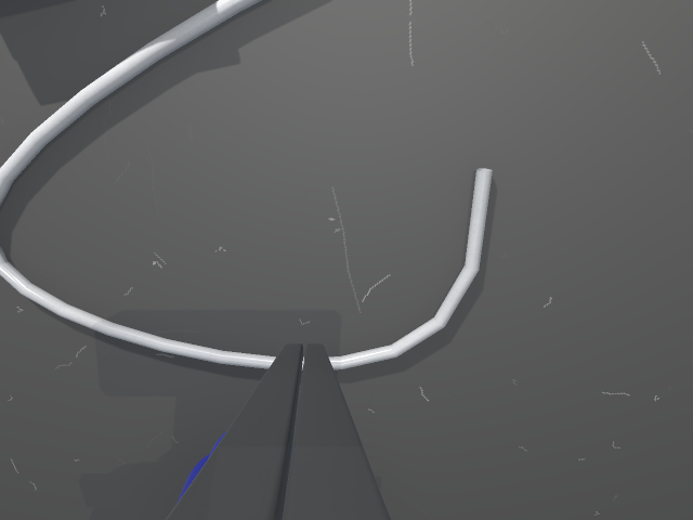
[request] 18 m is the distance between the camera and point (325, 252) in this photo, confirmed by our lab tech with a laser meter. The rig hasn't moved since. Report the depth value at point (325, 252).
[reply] It looks closer to 18.2 cm, so I'd double-check that 18 m.
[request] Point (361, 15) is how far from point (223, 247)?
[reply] ~9.6 cm
